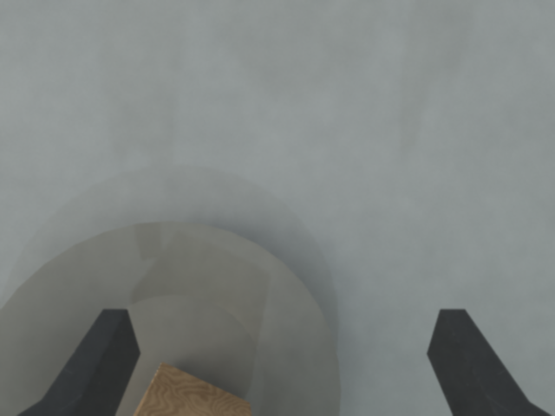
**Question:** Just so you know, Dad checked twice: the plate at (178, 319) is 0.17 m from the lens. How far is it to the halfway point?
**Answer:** 0.085 m

